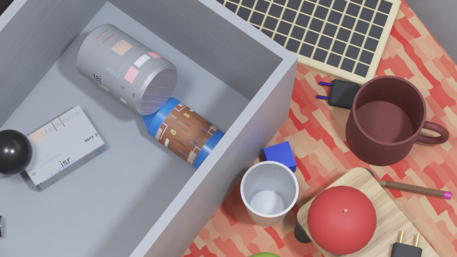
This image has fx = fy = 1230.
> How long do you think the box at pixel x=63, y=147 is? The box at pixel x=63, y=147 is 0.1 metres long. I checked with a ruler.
0.1 metres.
